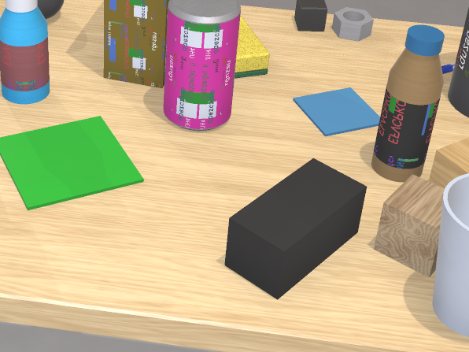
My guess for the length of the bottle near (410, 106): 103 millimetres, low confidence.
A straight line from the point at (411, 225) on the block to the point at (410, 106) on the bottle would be 115 millimetres long.
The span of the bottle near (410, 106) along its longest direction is 144 millimetres.
